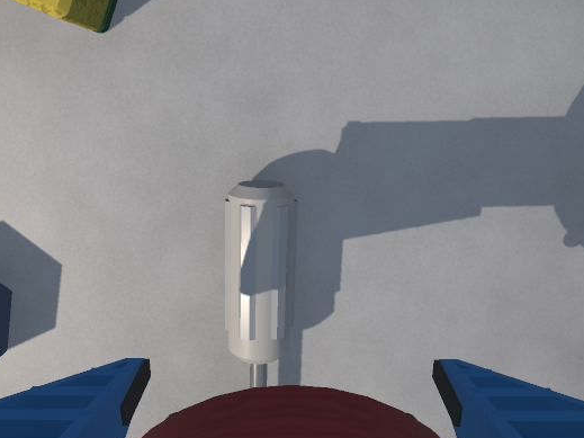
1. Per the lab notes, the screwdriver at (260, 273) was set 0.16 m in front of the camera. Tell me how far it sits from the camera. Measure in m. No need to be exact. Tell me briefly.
No need to estimate: it's 0.16 m.
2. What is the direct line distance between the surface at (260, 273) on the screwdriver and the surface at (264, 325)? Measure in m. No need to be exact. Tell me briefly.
I get 0.02 m.
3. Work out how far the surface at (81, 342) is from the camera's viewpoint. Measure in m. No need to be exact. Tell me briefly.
That's 0.19 m.
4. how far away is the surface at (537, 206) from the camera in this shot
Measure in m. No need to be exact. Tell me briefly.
The depth is 0.18 m.
